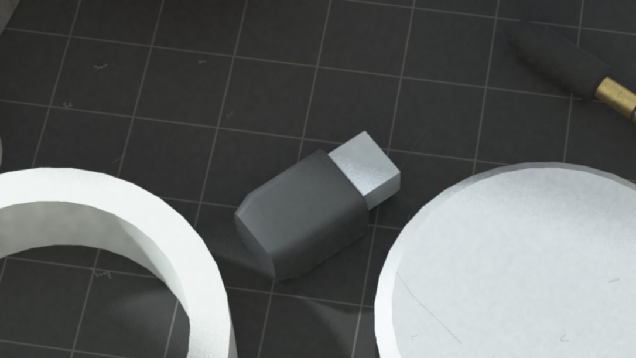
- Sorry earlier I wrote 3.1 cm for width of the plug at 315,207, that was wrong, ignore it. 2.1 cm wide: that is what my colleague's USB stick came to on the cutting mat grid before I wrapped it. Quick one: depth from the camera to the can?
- roughly 38.7 cm
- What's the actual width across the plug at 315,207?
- roughly 2.5 cm
